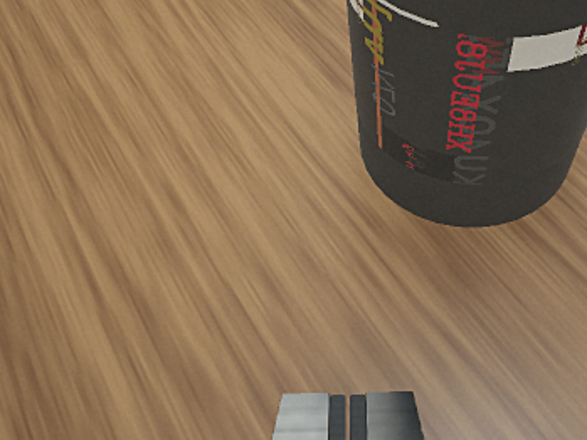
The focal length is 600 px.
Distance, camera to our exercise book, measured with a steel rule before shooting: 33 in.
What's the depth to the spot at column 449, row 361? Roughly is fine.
4 in.
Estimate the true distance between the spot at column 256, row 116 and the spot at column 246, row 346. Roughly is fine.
2 in.
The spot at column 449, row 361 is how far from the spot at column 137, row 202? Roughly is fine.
3 in.
